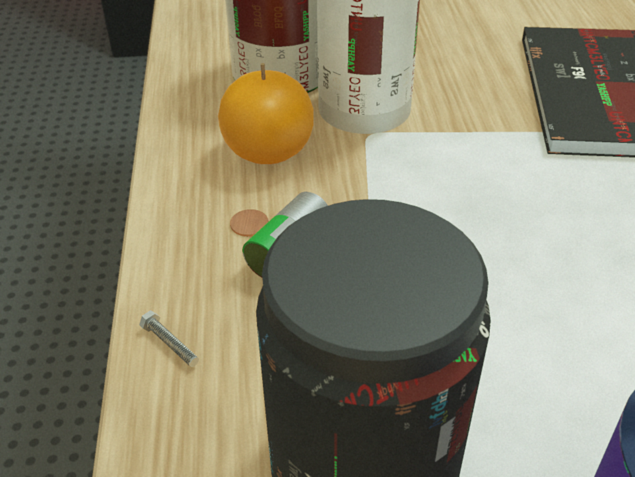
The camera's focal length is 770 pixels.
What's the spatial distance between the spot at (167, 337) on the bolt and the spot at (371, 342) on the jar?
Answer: 17.5 cm
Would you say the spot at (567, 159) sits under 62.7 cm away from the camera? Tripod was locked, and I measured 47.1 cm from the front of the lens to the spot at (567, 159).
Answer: Yep
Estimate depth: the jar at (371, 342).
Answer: 21.9 cm
